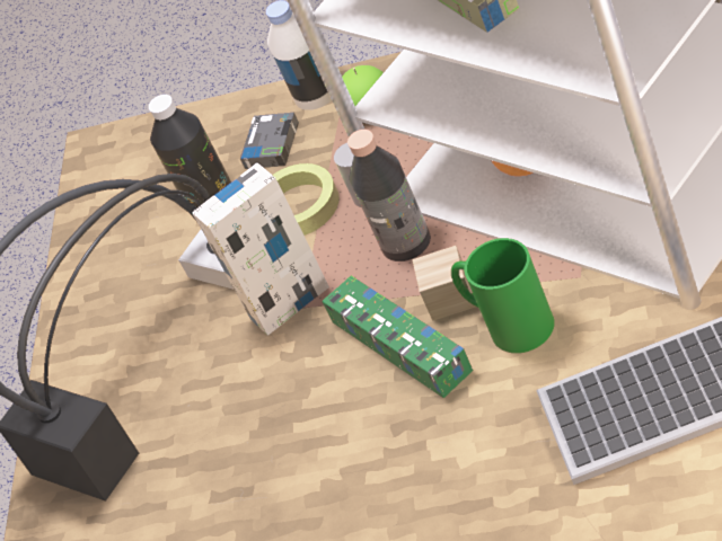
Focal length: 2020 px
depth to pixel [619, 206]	2.31 m
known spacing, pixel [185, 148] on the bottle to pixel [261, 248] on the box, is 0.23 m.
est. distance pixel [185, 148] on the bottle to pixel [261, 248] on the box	0.23 m
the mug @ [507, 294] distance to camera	2.05 m
